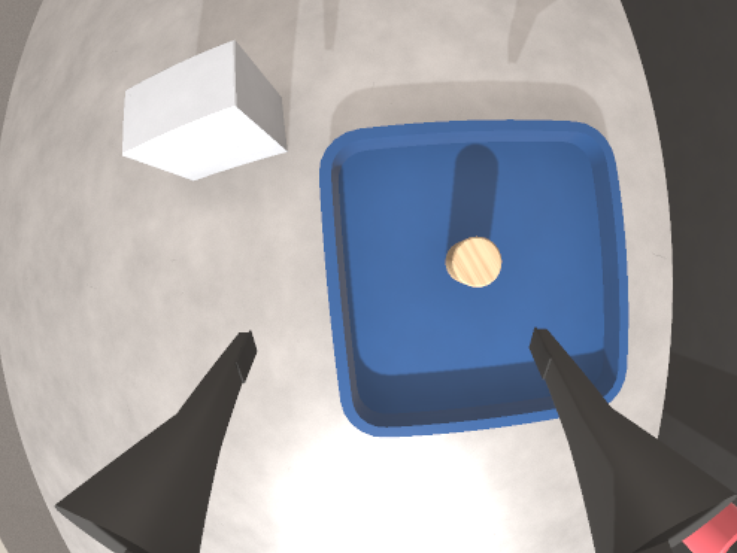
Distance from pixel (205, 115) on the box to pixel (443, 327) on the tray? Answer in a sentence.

Measured point to point, pixel (443, 327) on the tray and pixel (205, 115) on the box are 0.197 m apart.

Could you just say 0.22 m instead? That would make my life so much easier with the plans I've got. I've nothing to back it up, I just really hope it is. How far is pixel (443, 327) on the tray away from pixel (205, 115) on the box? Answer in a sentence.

In the real scene, pixel (443, 327) on the tray and pixel (205, 115) on the box are separated by 0.197 m, point to point.

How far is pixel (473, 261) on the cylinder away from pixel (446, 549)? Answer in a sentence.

The distance from pixel (473, 261) on the cylinder to pixel (446, 549) is 0.252 m.

